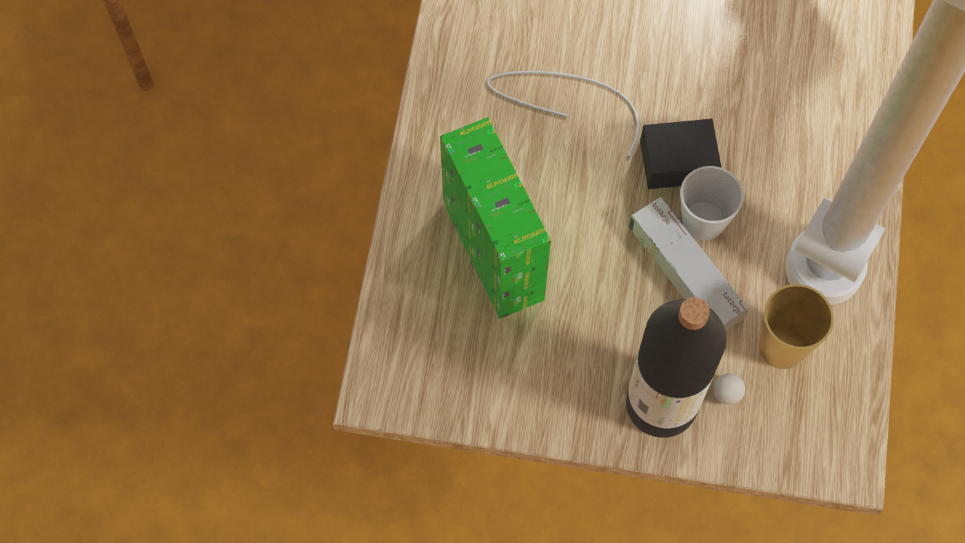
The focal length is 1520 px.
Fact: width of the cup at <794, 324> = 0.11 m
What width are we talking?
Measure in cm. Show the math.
True size: about 11.0 cm (as stated)
So the width is 11.0 cm.
